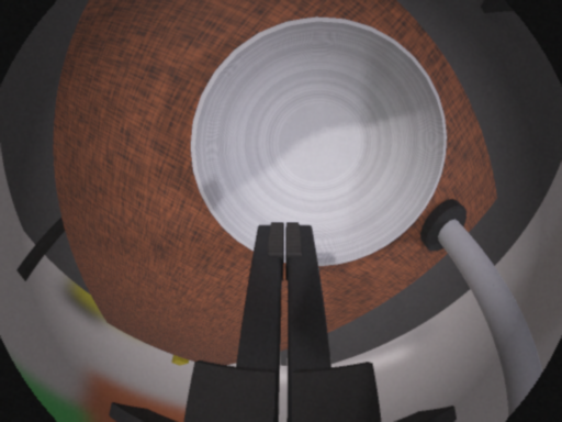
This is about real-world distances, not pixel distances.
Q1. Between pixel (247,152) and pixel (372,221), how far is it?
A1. Approx. 0.136 meters

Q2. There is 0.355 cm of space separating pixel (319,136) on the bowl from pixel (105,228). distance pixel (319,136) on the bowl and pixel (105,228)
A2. That 0.355 cm doesn't fit this picture. I'd estimate 0.355 meters.

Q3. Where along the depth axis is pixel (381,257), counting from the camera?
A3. Approx. 0.263 meters

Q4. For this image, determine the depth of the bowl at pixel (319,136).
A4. Approx. 0.162 meters

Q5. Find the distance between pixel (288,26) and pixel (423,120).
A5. Approx. 0.121 meters

